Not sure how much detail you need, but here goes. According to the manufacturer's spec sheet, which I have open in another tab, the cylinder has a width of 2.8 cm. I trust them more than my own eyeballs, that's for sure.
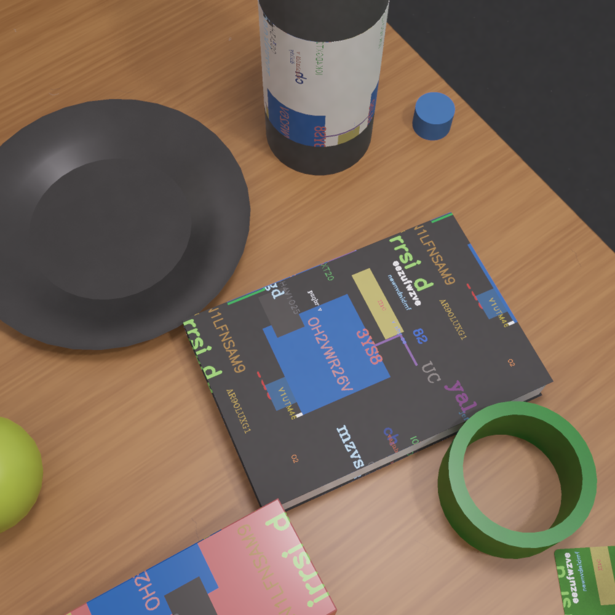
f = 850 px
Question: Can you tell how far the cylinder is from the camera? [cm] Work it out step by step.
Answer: Actual size ≈ 2.8 cm (as stated)
Opposite edges: (414, 111), (452, 121)
Size in the image = sqrt((452 - 414)^2 + (121 - 111)^2) = 39 px
Distance = focal length * actual size / size in the image = 850 * 2.8 / 39 = 61.0 cm
